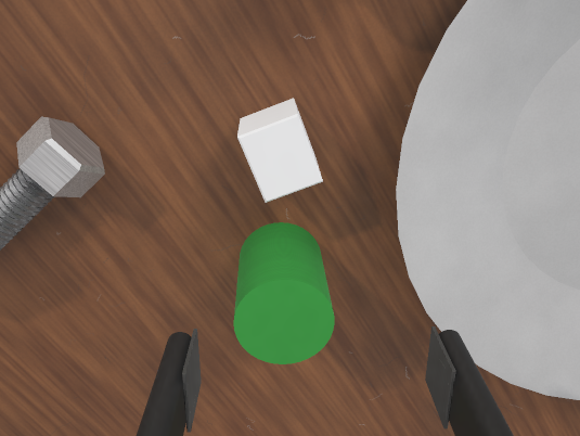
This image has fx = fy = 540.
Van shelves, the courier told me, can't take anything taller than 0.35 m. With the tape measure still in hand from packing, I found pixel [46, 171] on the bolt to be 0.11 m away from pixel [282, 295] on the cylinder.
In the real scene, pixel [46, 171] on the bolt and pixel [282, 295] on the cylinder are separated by 0.11 m, point to point.
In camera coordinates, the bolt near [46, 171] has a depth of 0.223 m.
